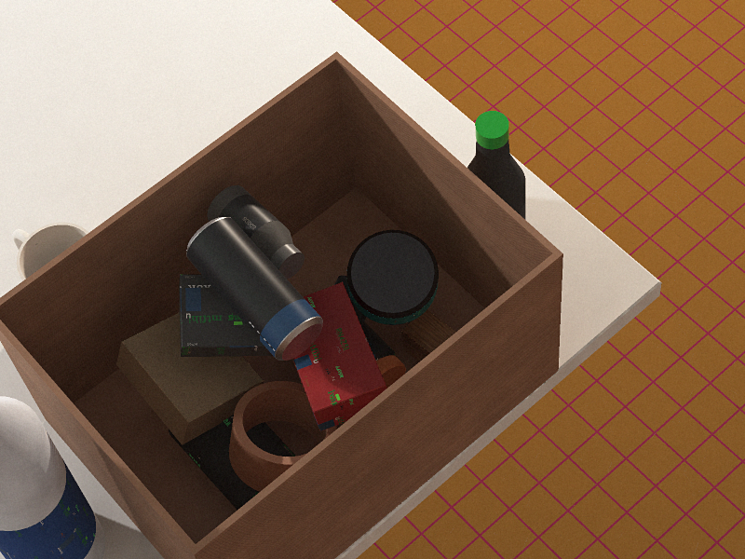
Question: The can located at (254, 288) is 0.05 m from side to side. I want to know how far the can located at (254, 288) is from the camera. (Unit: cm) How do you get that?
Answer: Physical size = 5.0 cm (given)
Endpoints: (231, 308), (276, 268)
Apparent size = √((276 - 231)² + (308 - 268)²) = 60 px
Focal length ≈ 1670 px
Depth = focal length × physical size / apparent size = 1670 × 5.0 / 60 = 139.2 cm
